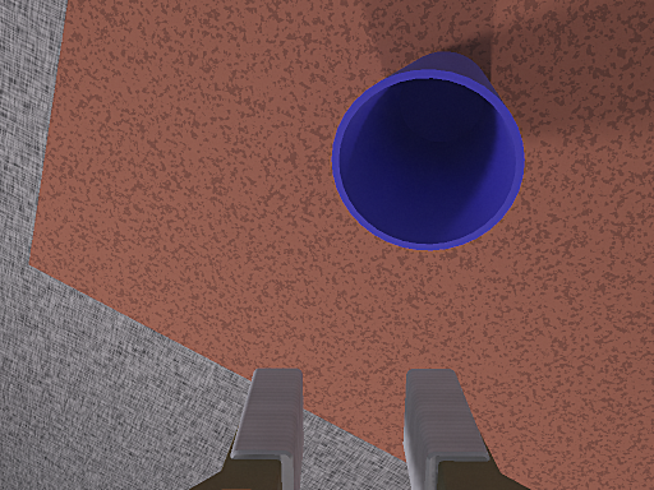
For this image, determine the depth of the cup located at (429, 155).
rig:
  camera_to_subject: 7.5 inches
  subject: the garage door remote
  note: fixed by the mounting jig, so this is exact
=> Approx. 11.6 inches.
